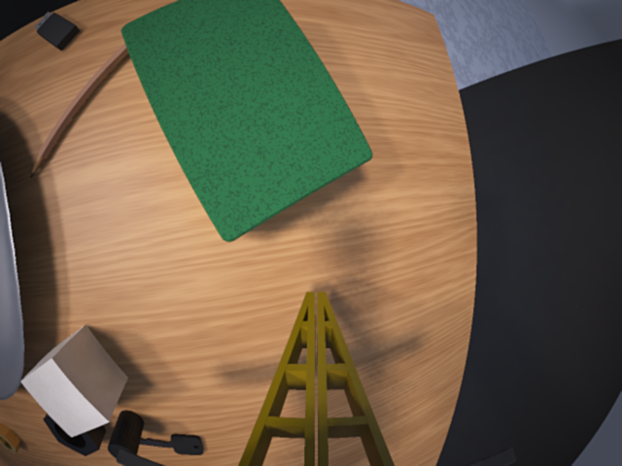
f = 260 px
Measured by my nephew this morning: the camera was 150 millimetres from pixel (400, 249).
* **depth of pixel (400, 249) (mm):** 150
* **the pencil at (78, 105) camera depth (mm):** 79
